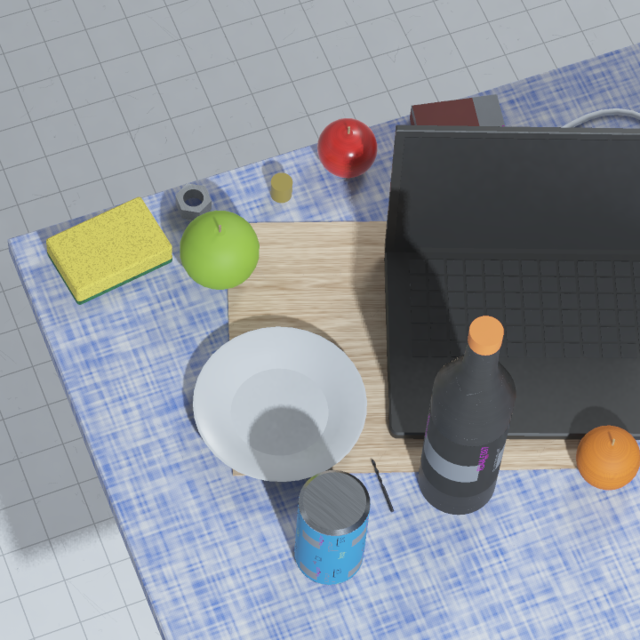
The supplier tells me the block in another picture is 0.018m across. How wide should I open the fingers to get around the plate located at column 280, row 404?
0.17m
